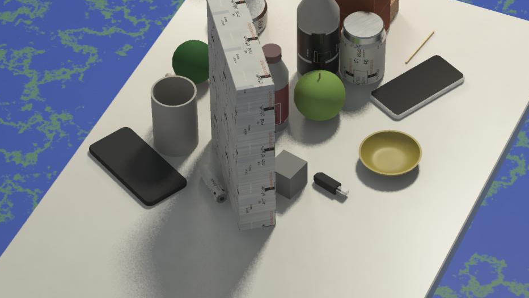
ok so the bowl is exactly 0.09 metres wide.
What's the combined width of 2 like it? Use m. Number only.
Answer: 0.18
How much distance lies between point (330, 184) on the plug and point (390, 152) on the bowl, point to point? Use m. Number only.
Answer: 0.11
